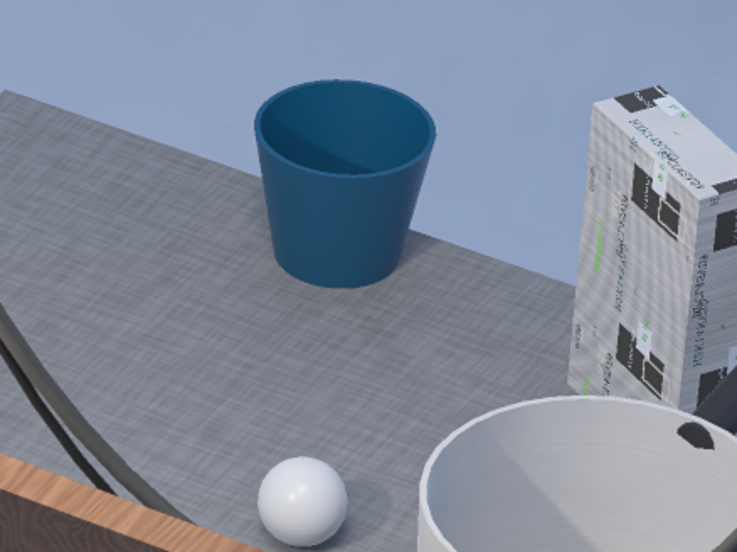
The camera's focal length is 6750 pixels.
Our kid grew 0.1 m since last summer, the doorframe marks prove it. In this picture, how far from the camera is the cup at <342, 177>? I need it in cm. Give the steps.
True span ≈ 7.9 cm
Edges: (263, 184), (421, 184)
Apparent span = 421 − 263 = 158 px
Depth = focal length × true span / apparent span = 6750 × 7.9 / 158 = 337.5 cm
